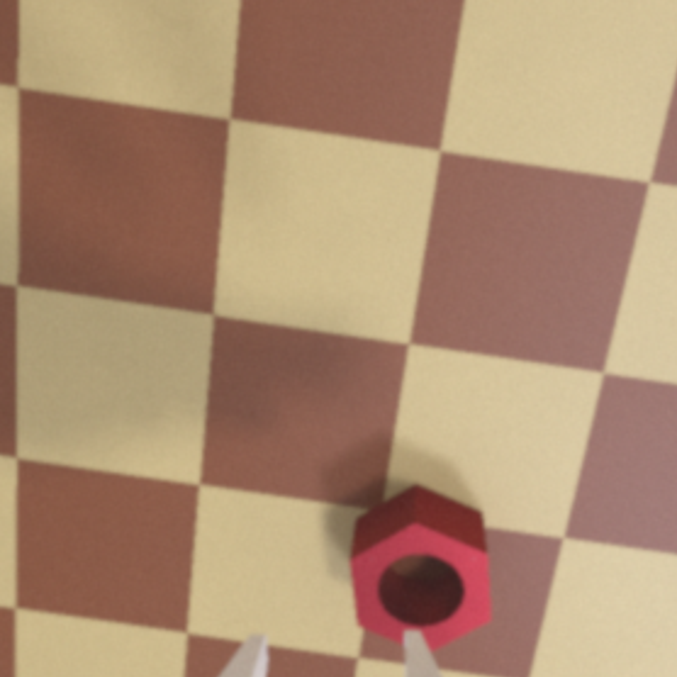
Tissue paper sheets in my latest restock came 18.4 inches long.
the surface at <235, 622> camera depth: 9.3 inches
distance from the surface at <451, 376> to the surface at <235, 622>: 3.6 inches
